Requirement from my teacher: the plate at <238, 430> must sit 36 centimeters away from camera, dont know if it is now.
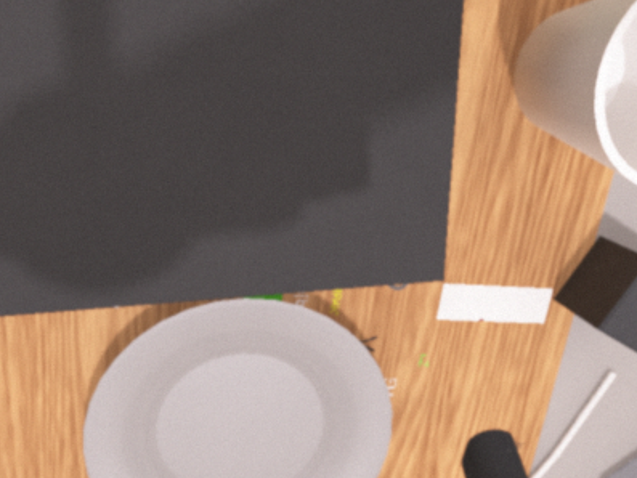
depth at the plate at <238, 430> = 30.6 centimeters
